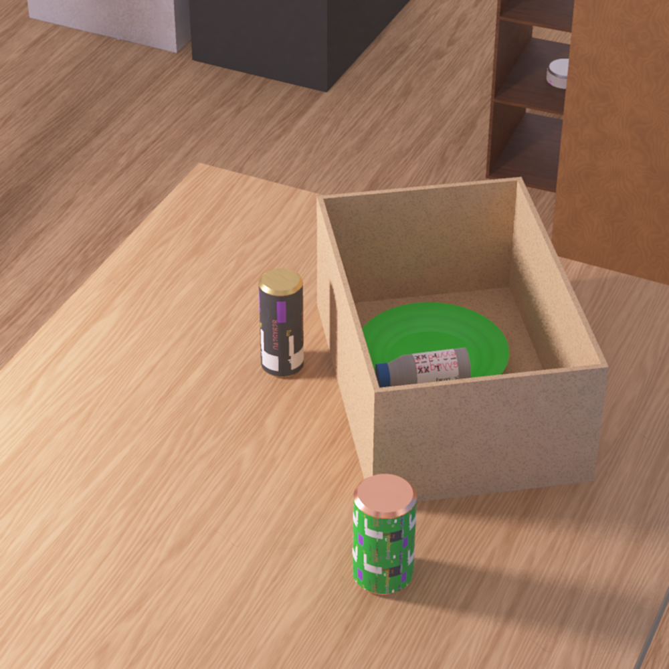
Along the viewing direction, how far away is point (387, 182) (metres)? about 4.05 meters
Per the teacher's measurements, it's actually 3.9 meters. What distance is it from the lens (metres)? 3.9 meters
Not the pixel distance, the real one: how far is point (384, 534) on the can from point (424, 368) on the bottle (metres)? about 0.31 meters
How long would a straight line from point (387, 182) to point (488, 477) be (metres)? about 2.03 meters
